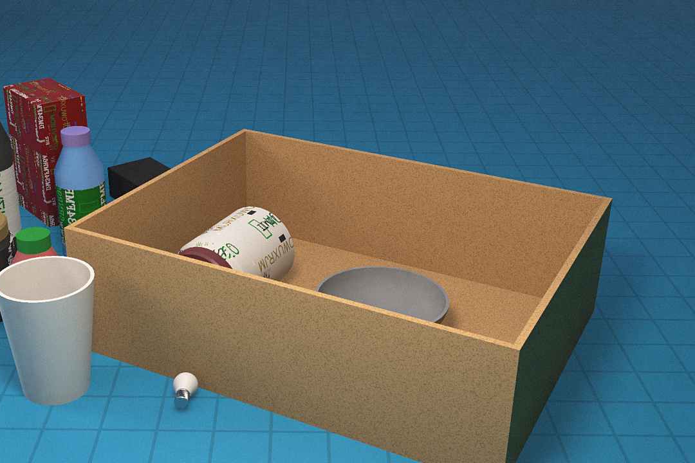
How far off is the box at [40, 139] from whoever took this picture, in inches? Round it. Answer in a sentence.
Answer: The camera sees the box at [40, 139] at a depth of 41 inches.
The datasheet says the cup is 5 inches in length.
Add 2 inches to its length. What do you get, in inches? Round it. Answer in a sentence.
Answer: Going by the figure you gave, it's 7 inches.
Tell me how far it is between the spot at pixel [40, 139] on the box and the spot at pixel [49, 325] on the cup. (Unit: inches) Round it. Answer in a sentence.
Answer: The 3D distance between the spot at pixel [40, 139] on the box and the spot at pixel [49, 325] on the cup comes to 15 inches.
